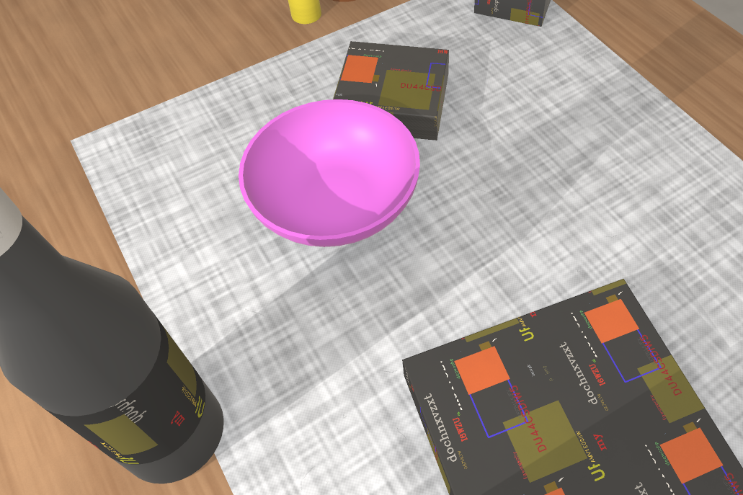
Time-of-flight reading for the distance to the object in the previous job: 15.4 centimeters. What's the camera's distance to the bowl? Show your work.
True size ≈ 12.5 cm
Edges: (238, 173), (418, 173)
Size in the image = 418 - 238 = 180 px
Focal length ≈ 690 px
Distance from the camera = focal length × true size / size in the image = 690 × 12.5 / 180 = 47.9 cm
